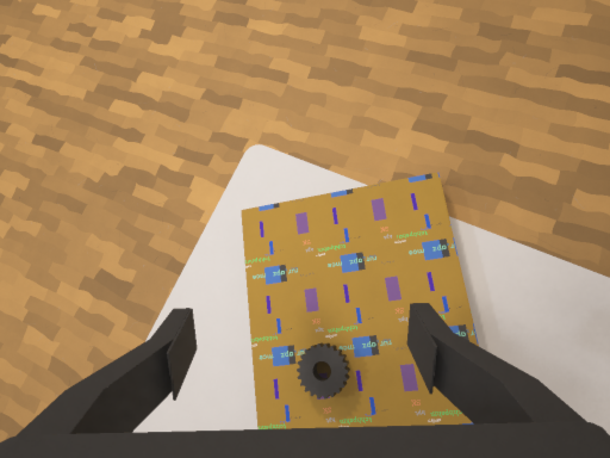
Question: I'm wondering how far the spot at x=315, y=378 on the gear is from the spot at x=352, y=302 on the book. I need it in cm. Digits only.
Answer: 6.2

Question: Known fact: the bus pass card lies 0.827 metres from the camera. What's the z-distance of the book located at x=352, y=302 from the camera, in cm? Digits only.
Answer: 29.6

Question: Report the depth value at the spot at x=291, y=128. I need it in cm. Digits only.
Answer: 37.1

